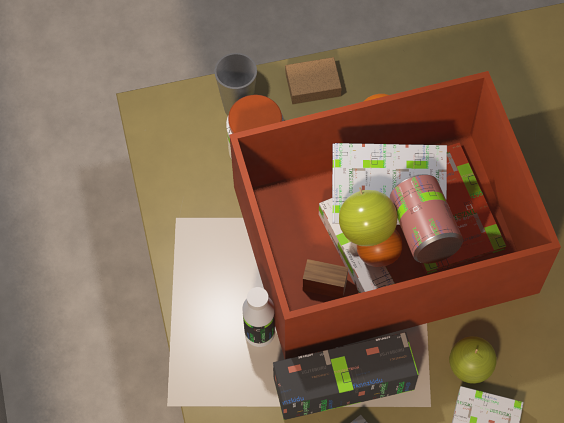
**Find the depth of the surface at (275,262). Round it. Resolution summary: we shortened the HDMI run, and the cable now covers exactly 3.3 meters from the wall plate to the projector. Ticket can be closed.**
1.9 meters

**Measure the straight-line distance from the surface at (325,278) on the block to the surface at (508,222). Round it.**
0.3 meters

